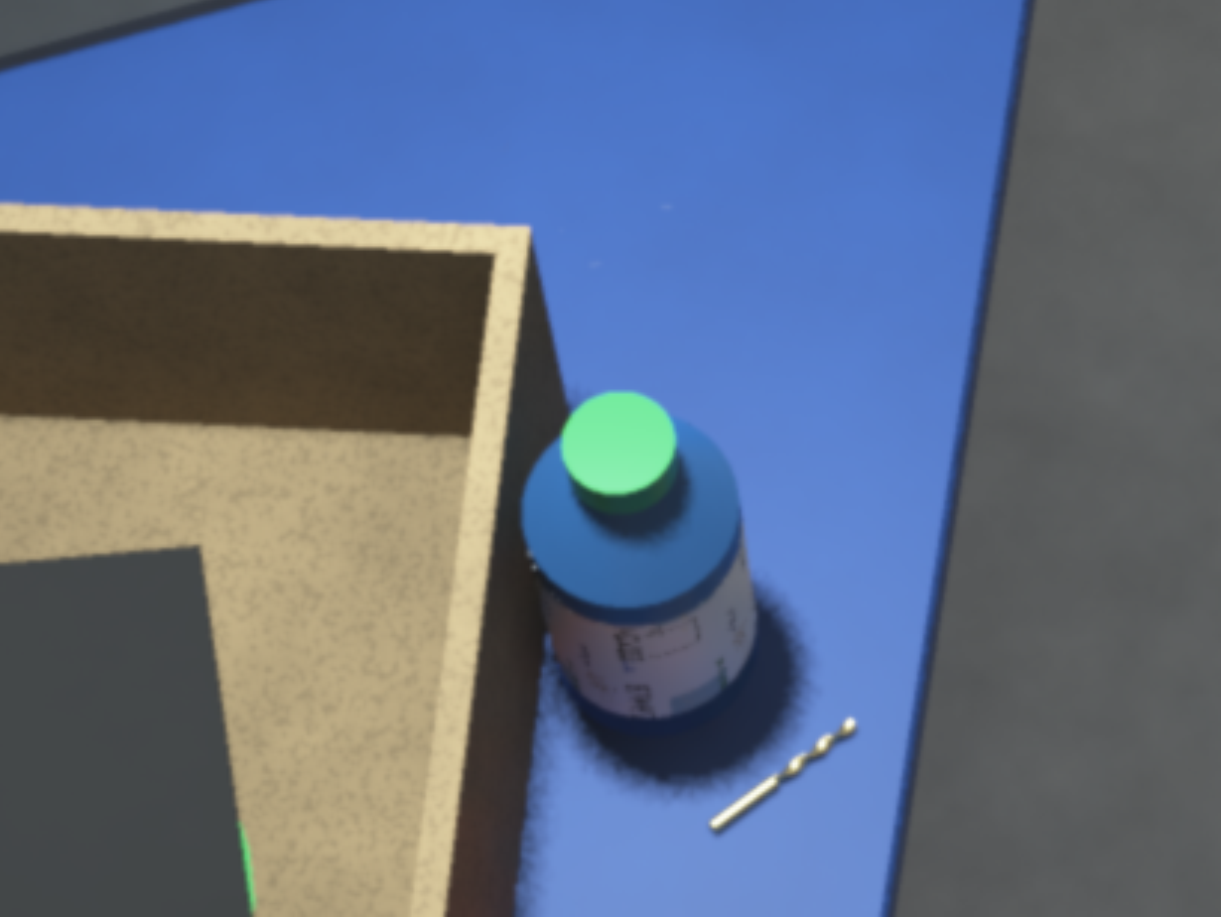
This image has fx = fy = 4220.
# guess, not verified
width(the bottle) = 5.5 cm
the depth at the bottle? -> I'd estimate 113.9 cm.
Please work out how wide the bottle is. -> My estimate is 5.8 cm.
